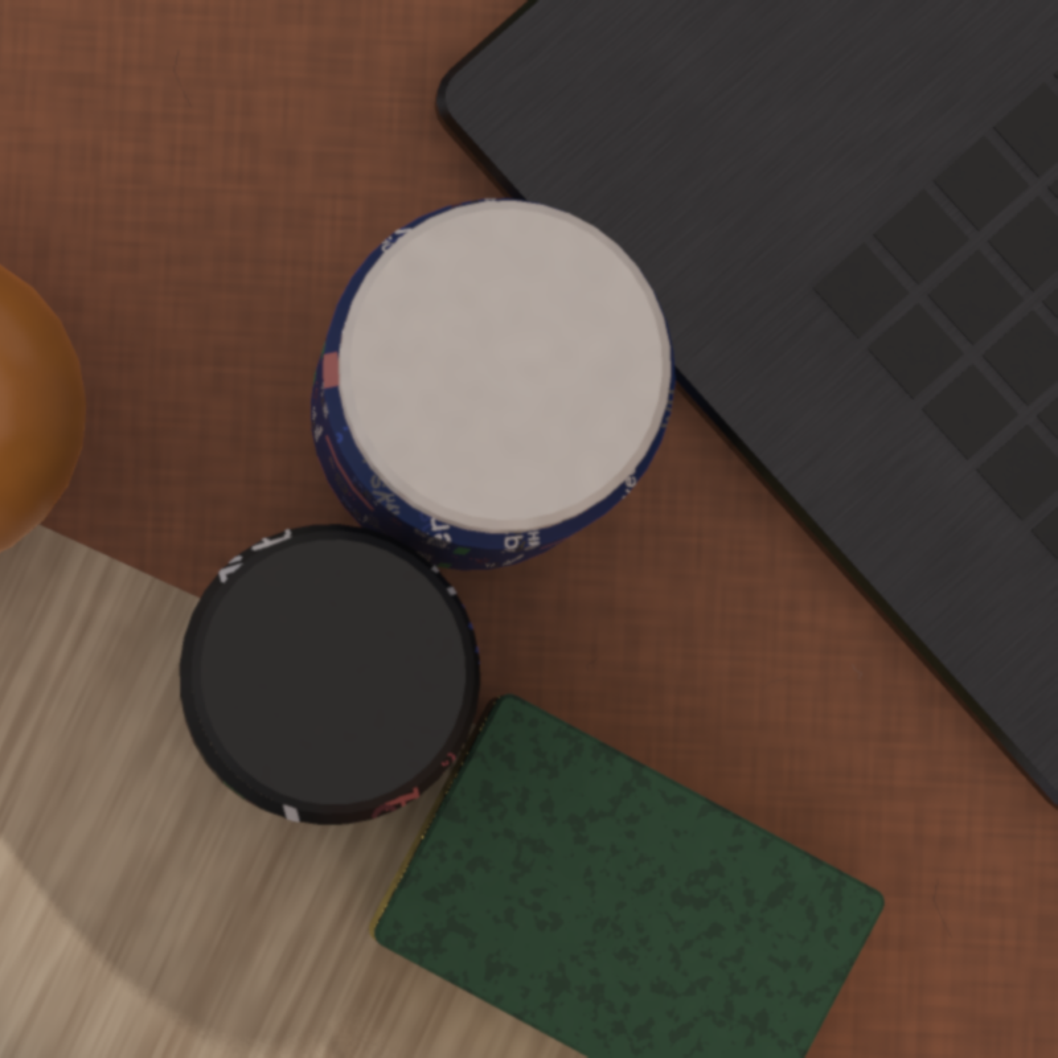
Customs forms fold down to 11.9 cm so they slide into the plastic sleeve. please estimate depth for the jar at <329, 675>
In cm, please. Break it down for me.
True size ≈ 6.6 cm
Opposite edges: (180, 674), (479, 674)
Apparent size = 479 - 180 = 299 px
Focal length ≈ 4250 px
Depth = focal length × true size / apparent size = 4250 × 6.6 / 299 = 93.8 cm
